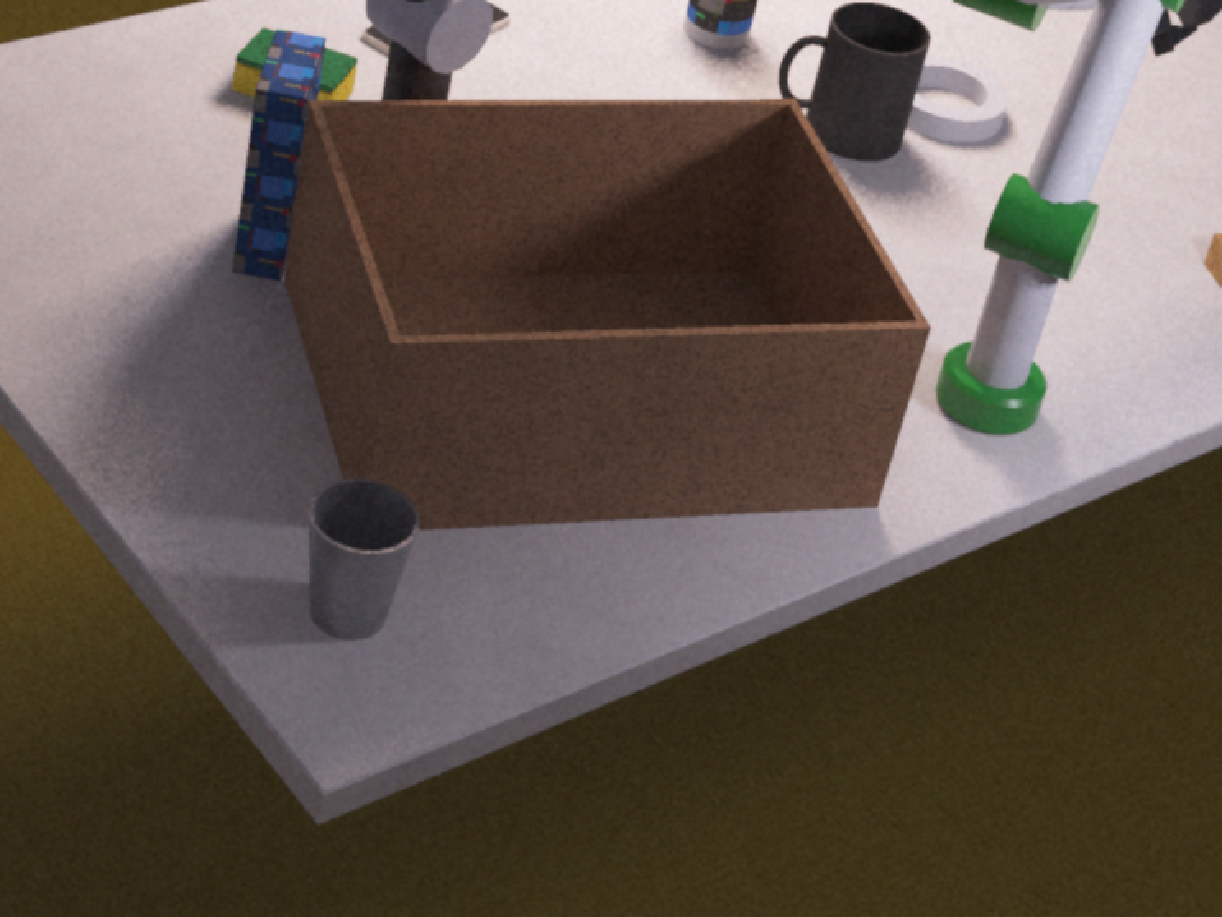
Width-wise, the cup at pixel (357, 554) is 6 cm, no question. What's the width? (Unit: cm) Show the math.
Physical size ≈ 6.0 cm (as stated)
So the width is 6.0 cm.
